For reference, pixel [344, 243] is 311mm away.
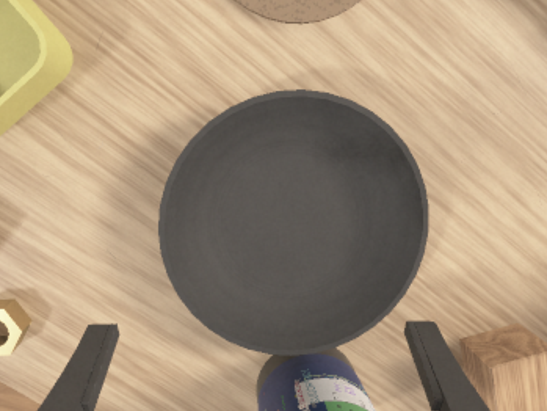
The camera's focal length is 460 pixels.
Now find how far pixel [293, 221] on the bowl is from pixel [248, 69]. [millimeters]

100

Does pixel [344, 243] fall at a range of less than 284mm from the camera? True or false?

False

